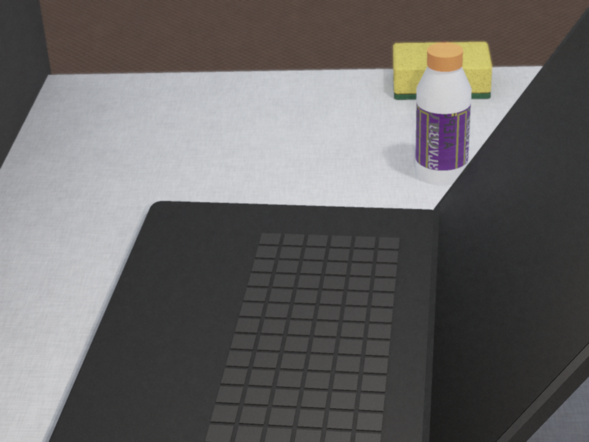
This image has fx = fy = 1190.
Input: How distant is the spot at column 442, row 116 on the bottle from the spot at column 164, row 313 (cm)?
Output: around 30cm
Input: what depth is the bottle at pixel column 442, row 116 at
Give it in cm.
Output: around 100cm
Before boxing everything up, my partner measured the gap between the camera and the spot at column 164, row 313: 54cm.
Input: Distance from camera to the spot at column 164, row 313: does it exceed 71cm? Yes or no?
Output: no
